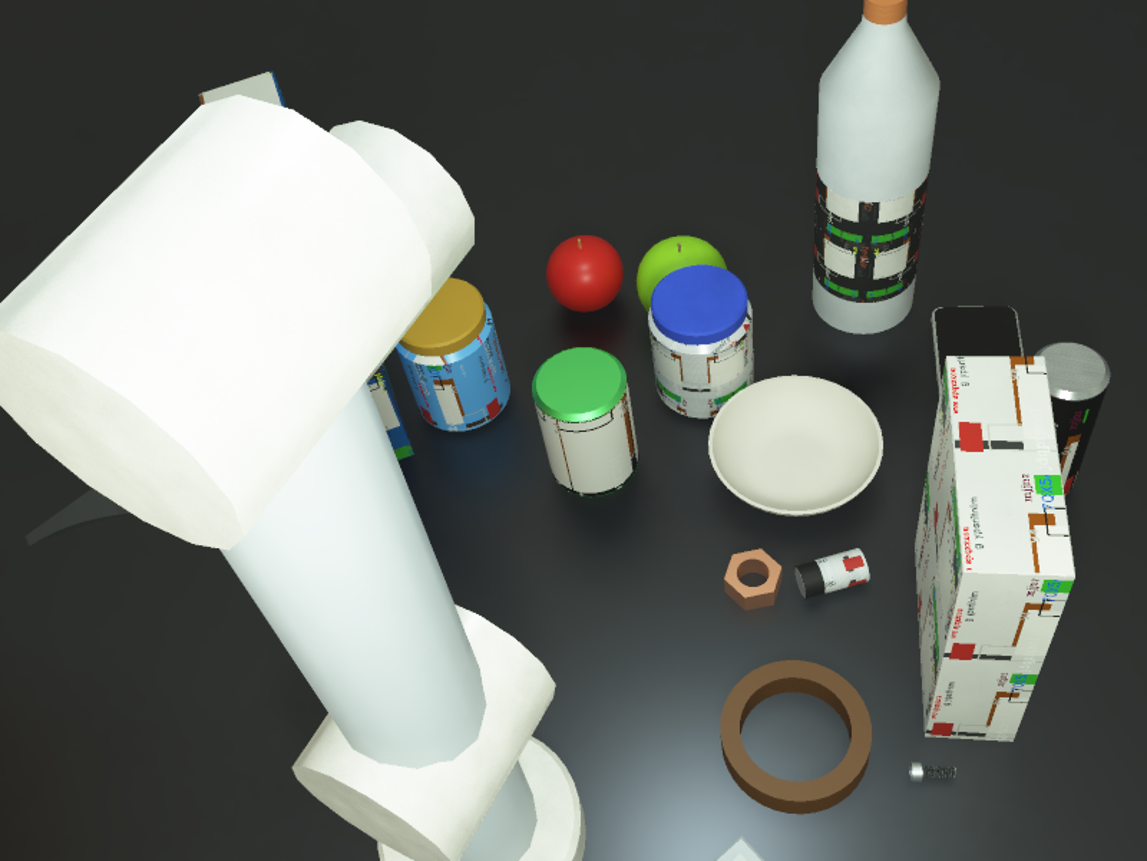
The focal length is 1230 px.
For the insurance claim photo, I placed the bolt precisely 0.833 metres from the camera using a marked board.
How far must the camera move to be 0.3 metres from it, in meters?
0.533

